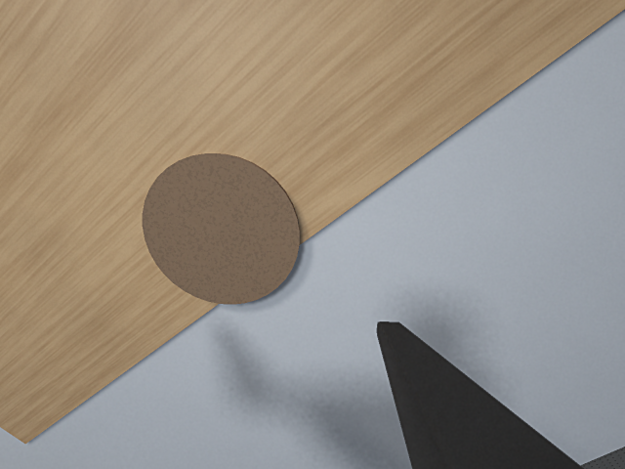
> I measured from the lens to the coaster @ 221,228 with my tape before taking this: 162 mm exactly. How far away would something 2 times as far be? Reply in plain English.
That would be 324 mm.
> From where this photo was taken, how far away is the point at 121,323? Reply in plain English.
The camera is 193 mm from the point at 121,323.
